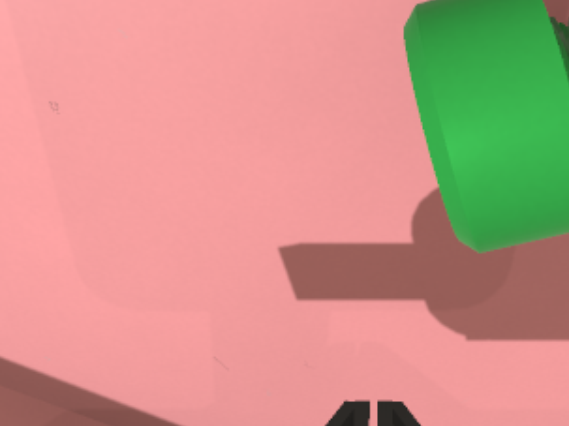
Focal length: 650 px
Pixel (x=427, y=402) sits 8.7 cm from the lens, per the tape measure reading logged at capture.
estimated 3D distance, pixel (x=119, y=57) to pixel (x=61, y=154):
1.3 cm.
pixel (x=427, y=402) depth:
8.7 cm.
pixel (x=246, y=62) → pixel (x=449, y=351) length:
4.5 cm.
